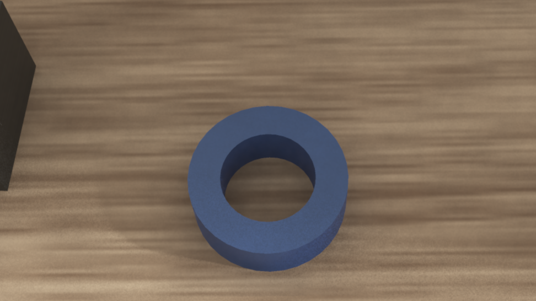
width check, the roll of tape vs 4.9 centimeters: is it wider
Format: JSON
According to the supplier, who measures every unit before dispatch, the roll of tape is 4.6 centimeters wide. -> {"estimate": false}
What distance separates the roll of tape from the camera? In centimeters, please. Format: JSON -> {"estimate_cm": 27.4}
